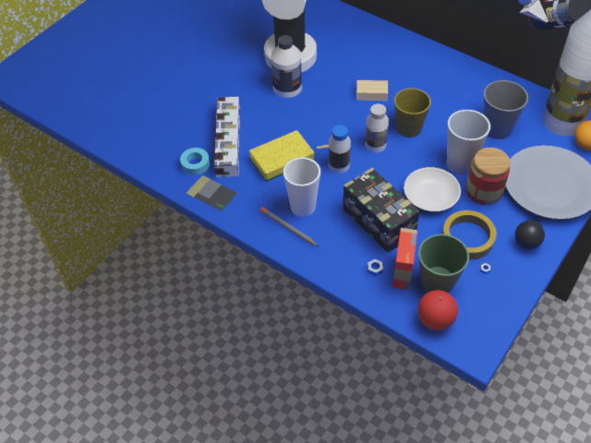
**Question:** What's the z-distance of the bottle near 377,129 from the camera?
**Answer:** 1.52 m or so.

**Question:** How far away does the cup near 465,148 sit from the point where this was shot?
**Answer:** That's 1.46 m.

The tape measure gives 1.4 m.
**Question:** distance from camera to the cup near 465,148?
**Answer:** It's 1.4 m, as stated.

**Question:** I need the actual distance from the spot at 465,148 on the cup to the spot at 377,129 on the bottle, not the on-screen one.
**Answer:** It comes to 0.17 m.

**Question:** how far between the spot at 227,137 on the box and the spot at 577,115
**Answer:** 0.68 m

